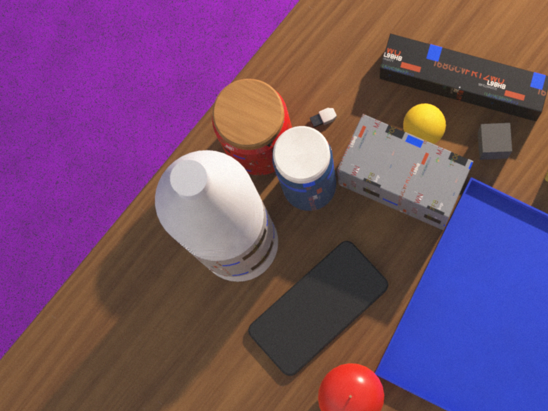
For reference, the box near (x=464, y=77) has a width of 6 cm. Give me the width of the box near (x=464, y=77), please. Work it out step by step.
True size: about 6.0 cm, as given
There's nothing to calculate: the width is 6.0 cm.
